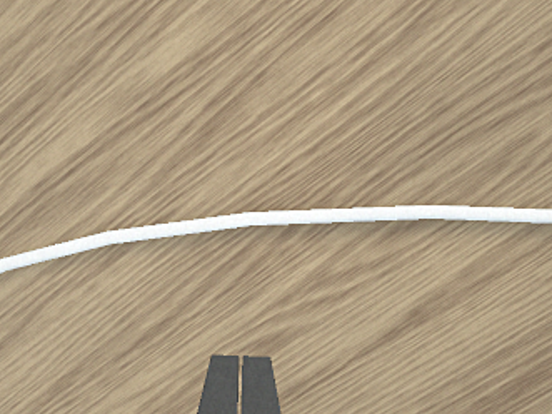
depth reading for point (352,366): 9.5 in
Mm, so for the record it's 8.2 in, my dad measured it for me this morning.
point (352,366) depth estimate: 8.2 in
